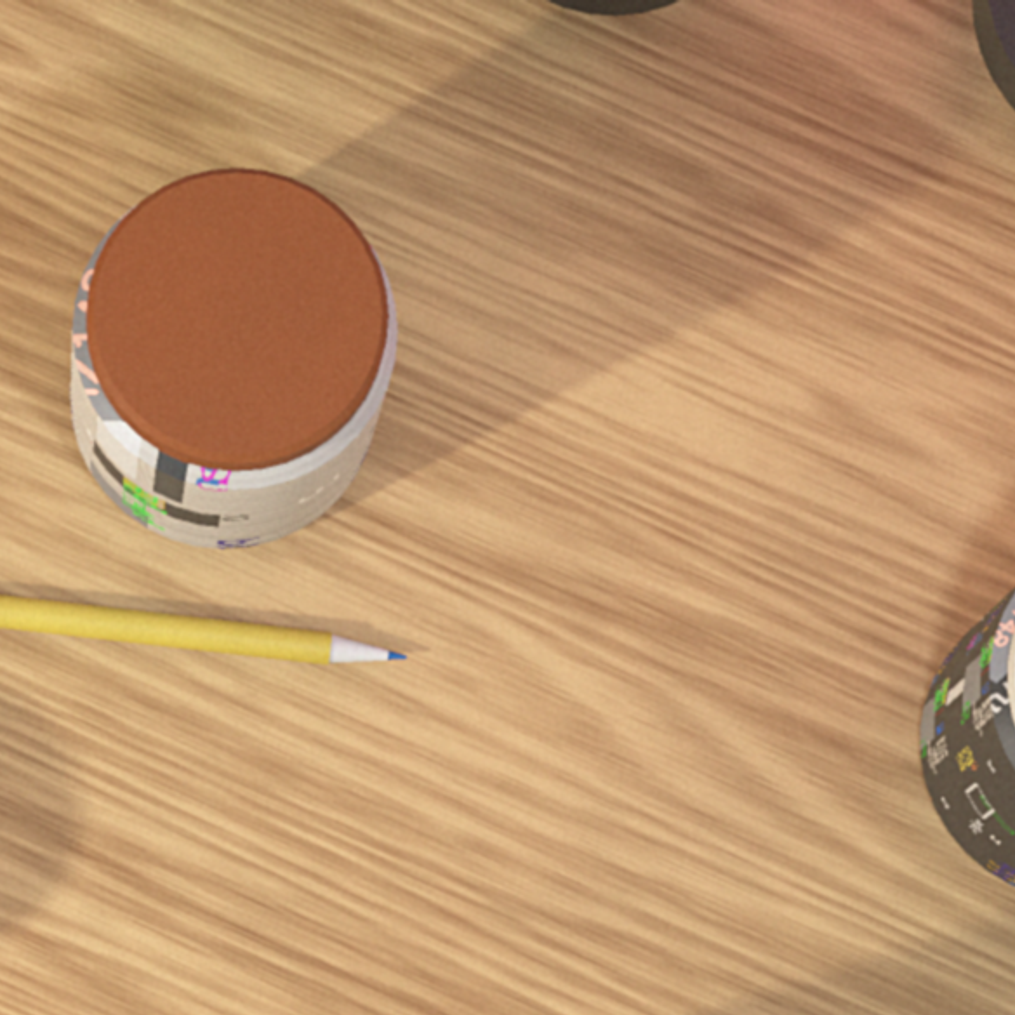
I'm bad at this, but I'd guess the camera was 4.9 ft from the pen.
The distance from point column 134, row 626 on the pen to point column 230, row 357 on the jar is 0.4 ft.
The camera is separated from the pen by 4.8 ft.
